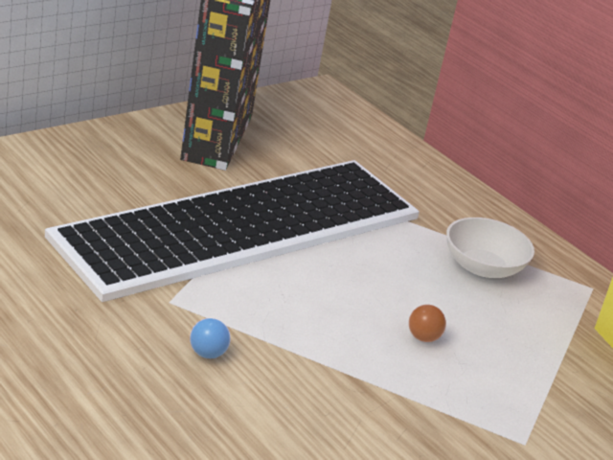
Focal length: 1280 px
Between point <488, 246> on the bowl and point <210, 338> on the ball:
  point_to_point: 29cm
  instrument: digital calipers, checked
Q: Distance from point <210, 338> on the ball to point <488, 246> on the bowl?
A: 29cm
